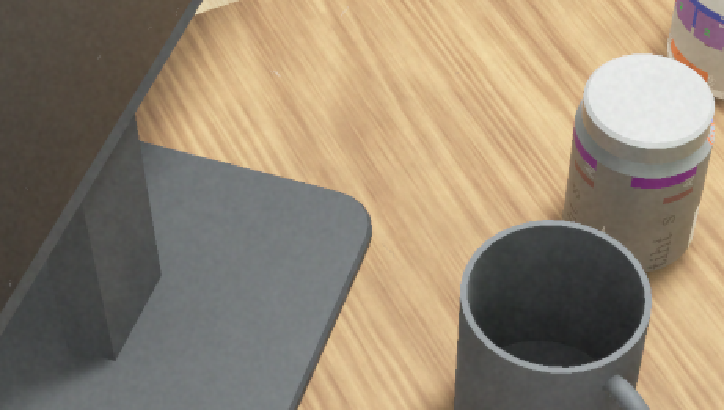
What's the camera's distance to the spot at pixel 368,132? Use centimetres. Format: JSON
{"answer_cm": 92.3}
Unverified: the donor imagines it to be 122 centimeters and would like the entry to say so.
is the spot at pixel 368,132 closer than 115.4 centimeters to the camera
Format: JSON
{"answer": true}
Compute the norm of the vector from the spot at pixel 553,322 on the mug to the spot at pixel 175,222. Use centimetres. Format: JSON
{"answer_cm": 20.4}
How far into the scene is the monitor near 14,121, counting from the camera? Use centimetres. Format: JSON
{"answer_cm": 61.8}
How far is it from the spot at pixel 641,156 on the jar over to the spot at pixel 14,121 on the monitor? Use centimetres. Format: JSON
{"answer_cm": 30.9}
